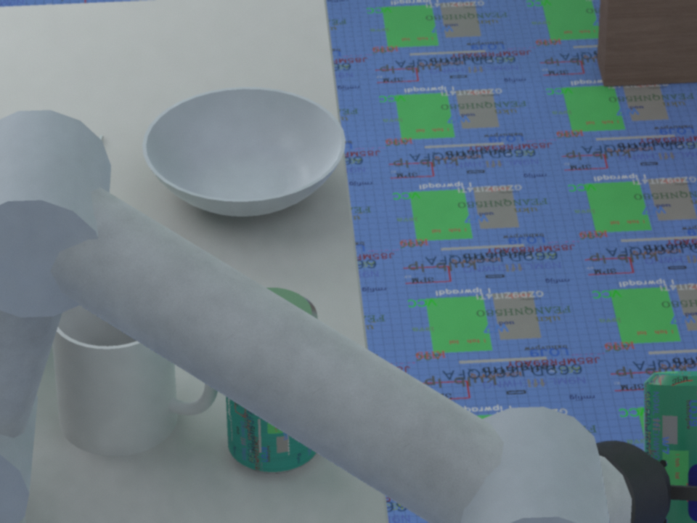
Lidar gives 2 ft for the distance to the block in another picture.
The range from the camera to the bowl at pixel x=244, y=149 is 7.7 ft.
